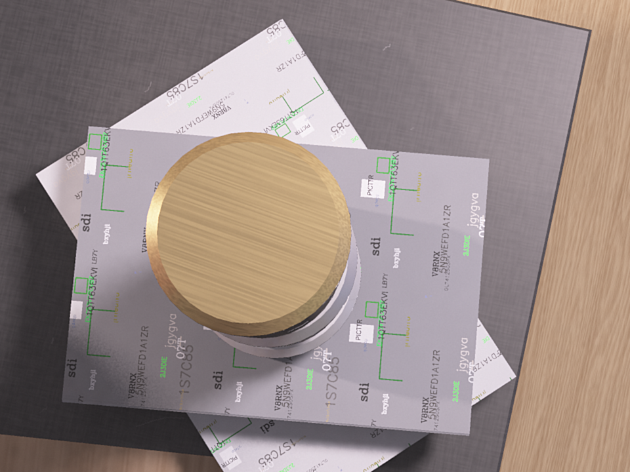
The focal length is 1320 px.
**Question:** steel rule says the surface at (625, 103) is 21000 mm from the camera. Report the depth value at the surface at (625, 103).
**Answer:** About 1450 mm, going by the photo. Is 21000 mm a typo?

